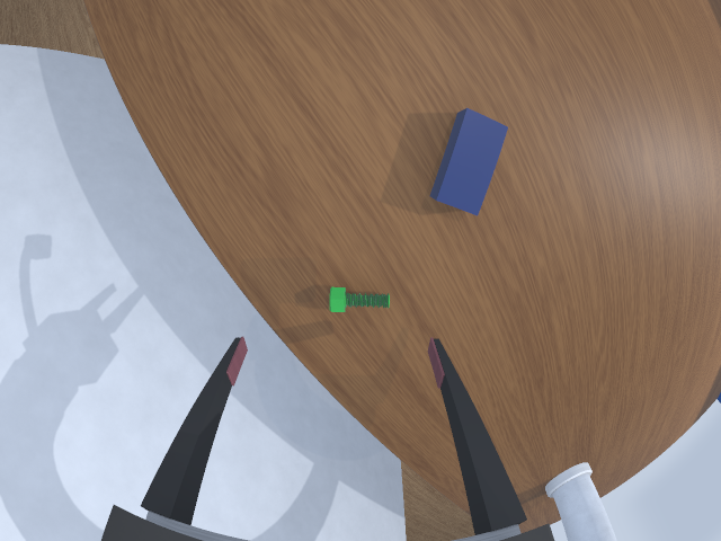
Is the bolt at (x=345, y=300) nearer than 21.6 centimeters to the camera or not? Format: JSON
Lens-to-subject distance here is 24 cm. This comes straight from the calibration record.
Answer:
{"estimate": false}
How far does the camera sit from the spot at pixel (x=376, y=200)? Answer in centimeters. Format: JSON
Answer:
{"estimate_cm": 22.4}
